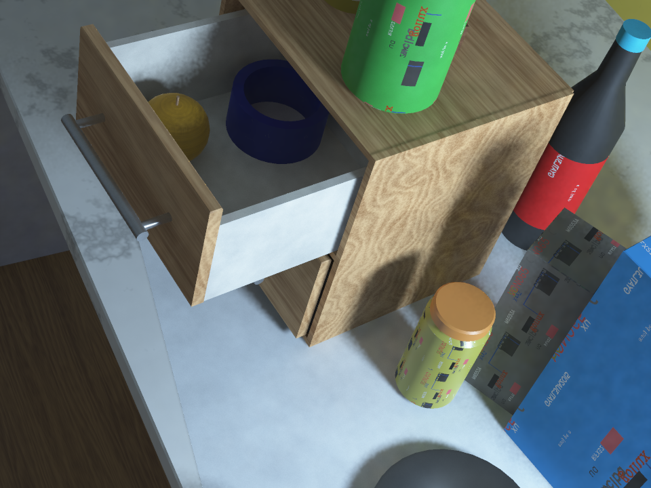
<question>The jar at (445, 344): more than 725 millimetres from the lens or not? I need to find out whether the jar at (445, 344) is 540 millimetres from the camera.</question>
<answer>Yes.</answer>
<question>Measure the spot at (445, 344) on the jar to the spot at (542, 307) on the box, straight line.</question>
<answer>95 millimetres.</answer>
